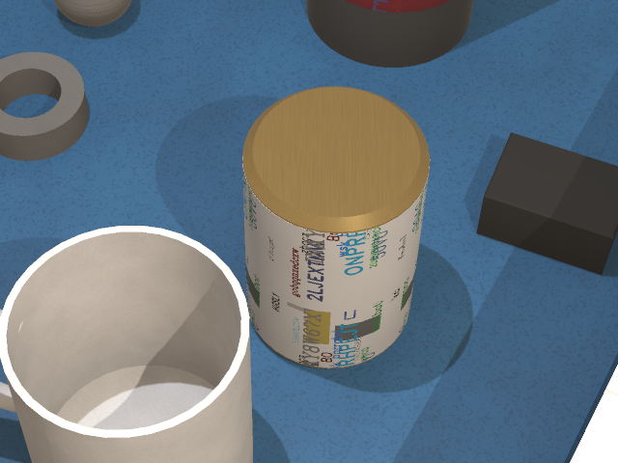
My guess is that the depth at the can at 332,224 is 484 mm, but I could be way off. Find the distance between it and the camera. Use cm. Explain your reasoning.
True span ≈ 7.2 cm
Edge pixels: (244, 227), (421, 227)
Span in pixels = 421 - 244 = 177 px
Focal length ≈ 1430 px
Distance from the camera = focal length × true span / span in pixels = 1430 × 7.2 / 177 = 58.2 cm
